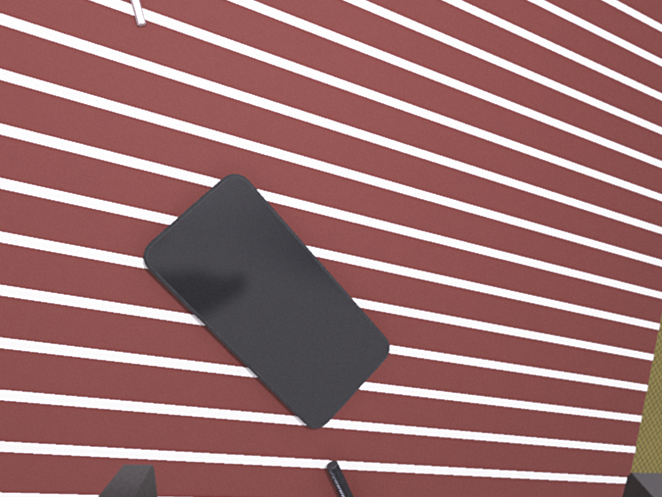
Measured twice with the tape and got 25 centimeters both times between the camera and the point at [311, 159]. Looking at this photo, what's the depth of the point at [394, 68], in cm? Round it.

26

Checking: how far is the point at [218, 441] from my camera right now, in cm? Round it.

24

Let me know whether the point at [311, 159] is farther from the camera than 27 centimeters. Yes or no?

no

